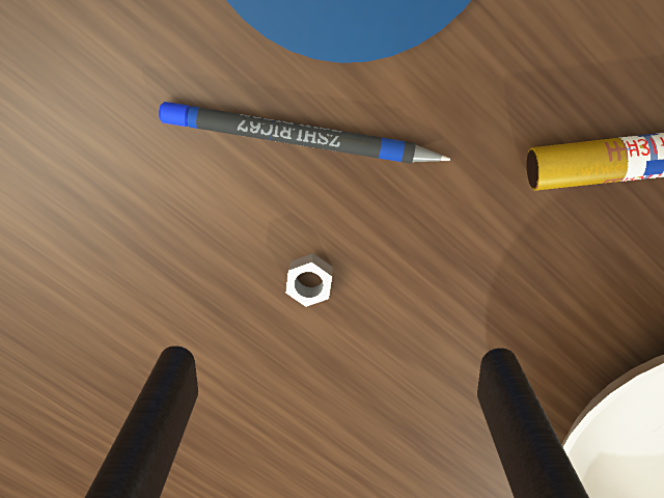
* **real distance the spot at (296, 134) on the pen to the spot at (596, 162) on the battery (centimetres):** 9.7
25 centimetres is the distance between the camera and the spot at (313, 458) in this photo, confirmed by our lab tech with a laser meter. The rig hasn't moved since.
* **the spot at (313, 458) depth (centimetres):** 25
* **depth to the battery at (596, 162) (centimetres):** 17.7
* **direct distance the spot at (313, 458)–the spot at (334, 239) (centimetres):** 10.8
